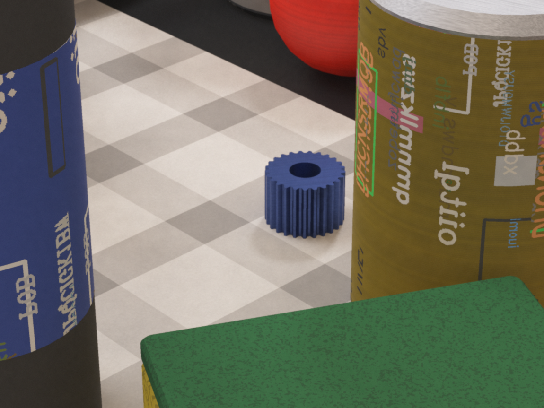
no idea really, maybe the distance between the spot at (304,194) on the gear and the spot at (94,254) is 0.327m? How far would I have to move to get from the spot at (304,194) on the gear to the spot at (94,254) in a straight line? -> 0.069m
